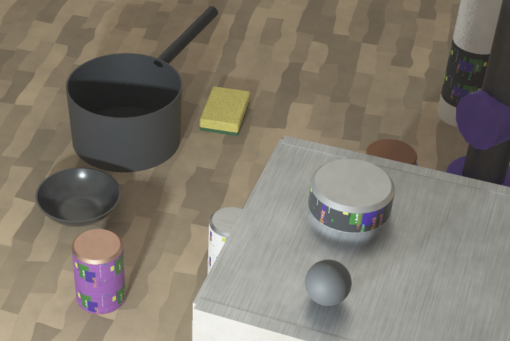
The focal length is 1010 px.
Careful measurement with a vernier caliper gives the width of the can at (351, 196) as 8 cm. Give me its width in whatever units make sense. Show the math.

Real size = 8.0 cm (given)
There's nothing to calculate: the width is 8.0 cm.
